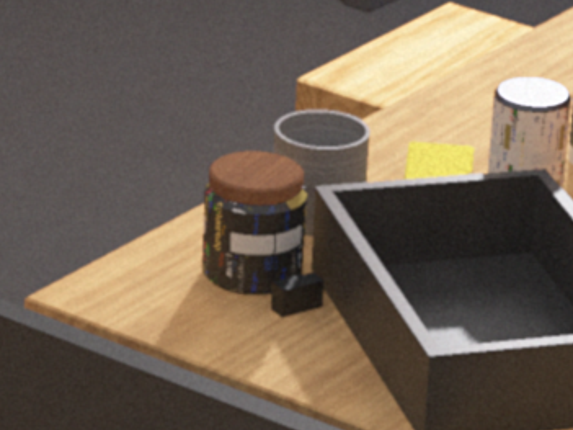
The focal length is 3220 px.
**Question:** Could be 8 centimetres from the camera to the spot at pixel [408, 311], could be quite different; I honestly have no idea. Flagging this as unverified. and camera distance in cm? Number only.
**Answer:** 243

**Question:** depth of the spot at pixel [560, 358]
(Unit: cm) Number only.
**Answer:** 240

